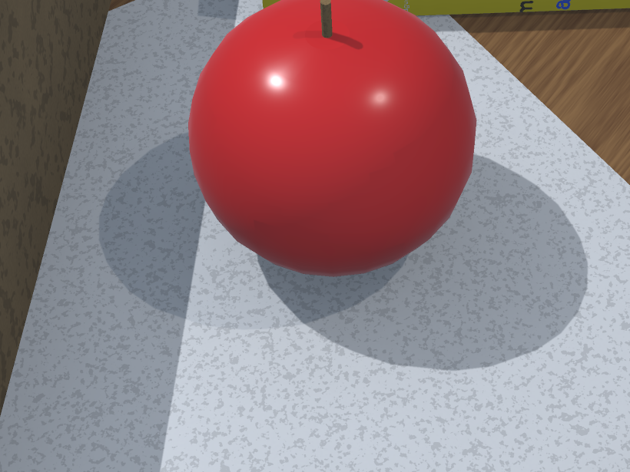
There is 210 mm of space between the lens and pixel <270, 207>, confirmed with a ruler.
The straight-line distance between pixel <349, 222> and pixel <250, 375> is 38 mm.
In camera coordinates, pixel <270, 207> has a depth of 210 mm.
